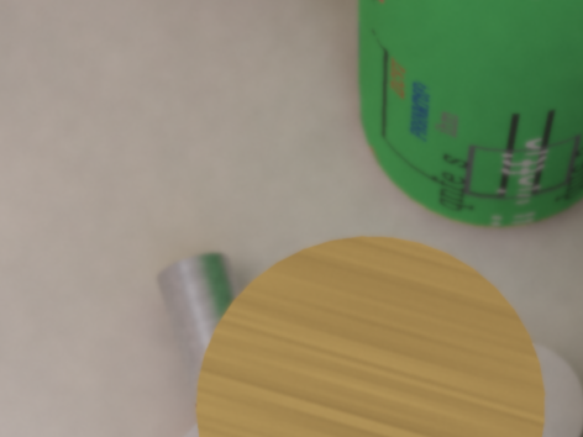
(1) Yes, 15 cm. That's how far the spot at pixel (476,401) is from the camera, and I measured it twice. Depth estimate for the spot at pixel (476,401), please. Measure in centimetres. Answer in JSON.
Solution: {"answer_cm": 15}
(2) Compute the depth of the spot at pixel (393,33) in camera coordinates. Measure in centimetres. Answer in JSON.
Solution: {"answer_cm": 28.6}
